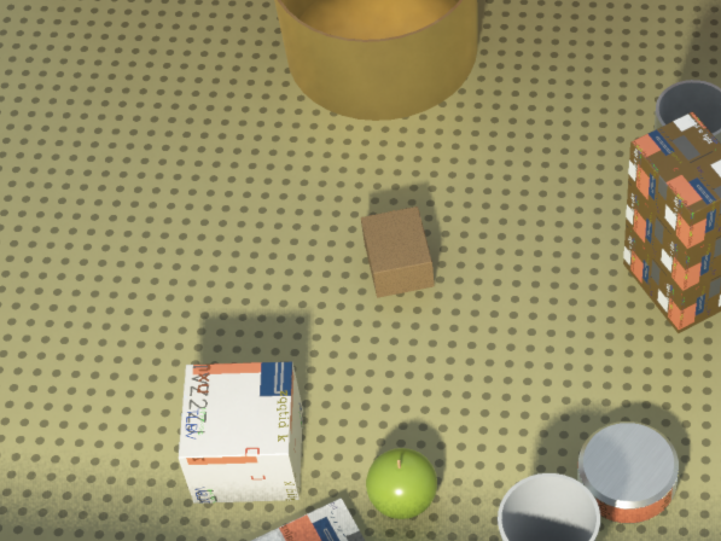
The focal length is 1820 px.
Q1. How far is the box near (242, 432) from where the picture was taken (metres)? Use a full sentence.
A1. In camera coordinates, the box near (242, 432) has a depth of 1.51 m.

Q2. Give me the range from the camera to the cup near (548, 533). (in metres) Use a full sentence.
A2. Seen from the camera, the cup near (548, 533) lies at a depth of 1.51 m.

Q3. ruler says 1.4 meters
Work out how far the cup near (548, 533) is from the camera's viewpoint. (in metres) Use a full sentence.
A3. Along the camera's viewing axis, the cup near (548, 533) is 1.4 m out.

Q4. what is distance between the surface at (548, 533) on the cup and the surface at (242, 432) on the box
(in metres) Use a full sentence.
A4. Going straight from the surface at (548, 533) on the cup to the surface at (242, 432) on the box covers 0.25 m.

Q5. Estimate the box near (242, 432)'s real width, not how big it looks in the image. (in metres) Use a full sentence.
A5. The width across the box near (242, 432) works out to 0.09 m.

